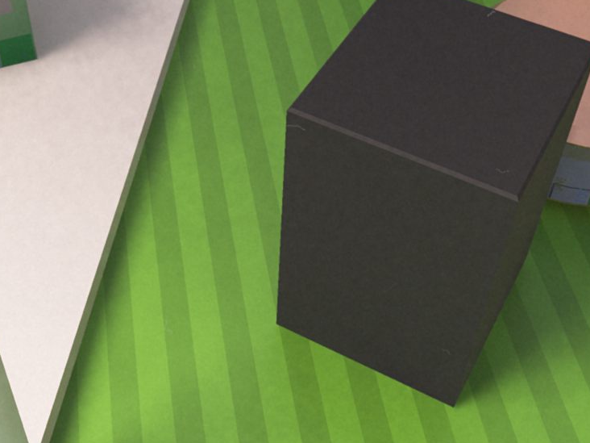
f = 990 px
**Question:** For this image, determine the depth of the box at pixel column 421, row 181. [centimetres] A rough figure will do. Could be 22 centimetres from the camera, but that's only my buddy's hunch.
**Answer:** approx. 23 centimetres

